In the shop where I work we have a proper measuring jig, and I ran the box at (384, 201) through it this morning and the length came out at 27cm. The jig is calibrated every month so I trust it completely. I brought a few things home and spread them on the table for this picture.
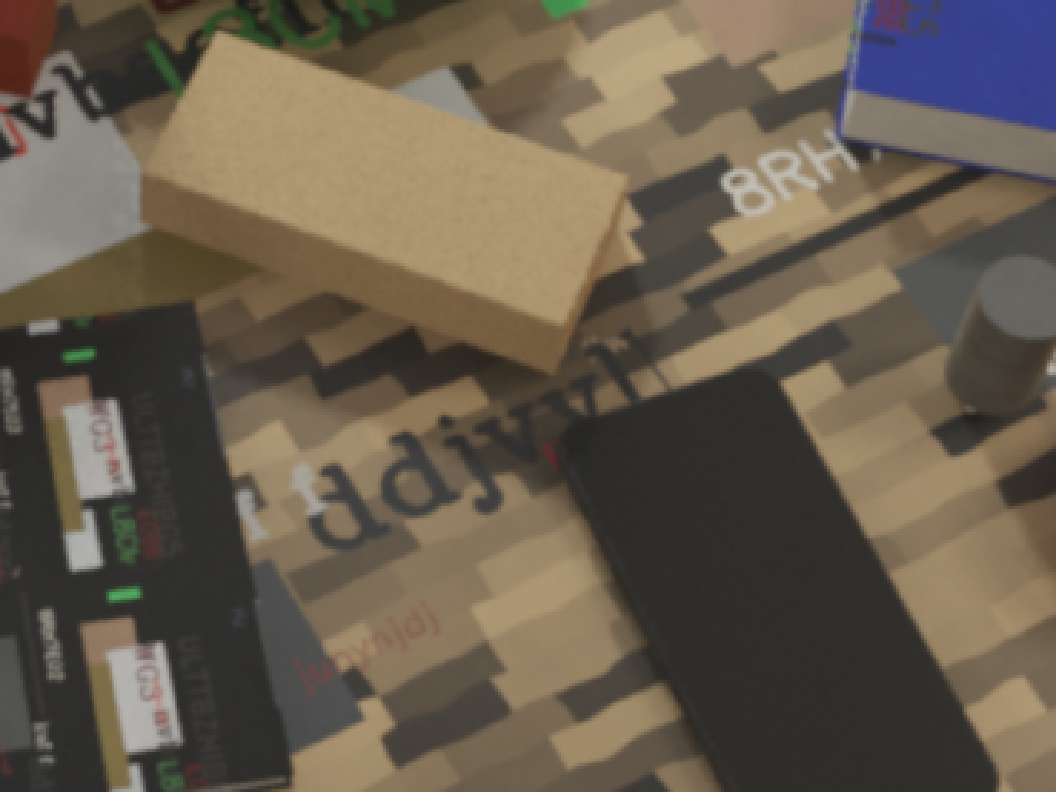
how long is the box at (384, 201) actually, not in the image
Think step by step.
Physical span = 27.0 cm, as given
So the length is 27.0 cm.
